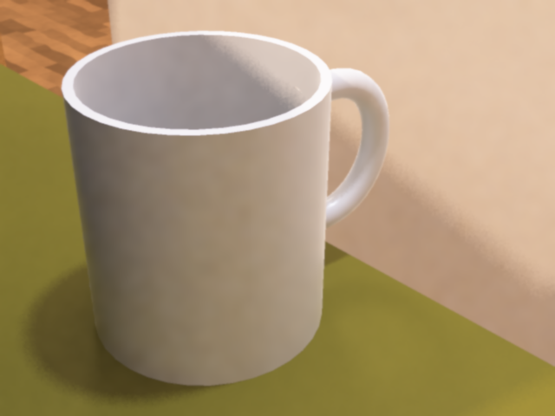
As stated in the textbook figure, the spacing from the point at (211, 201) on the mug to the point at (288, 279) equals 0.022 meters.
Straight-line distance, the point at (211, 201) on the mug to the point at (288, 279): 0.022 meters.
